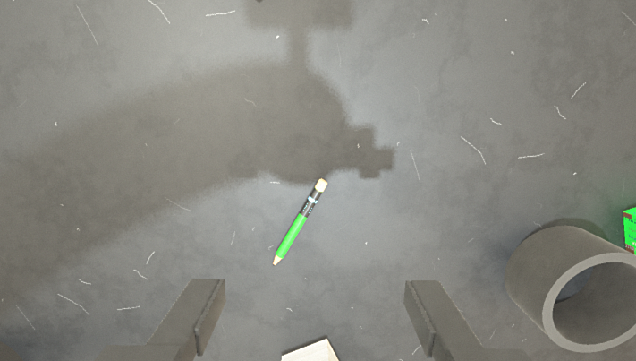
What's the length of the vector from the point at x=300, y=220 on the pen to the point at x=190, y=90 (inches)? The segment joining the point at x=300, y=220 on the pen and the point at x=190, y=90 has a length of 5.3 in.
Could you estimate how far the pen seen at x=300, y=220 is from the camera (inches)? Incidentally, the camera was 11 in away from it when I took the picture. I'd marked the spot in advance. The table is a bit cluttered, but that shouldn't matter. The pen seen at x=300, y=220 has a depth from the camera of 11 in.
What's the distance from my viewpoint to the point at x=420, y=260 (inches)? The distance from the camera to the point at x=420, y=260 is 12 in.
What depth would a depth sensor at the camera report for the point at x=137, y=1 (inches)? The point at x=137, y=1 is at a depth of 9.2 in.
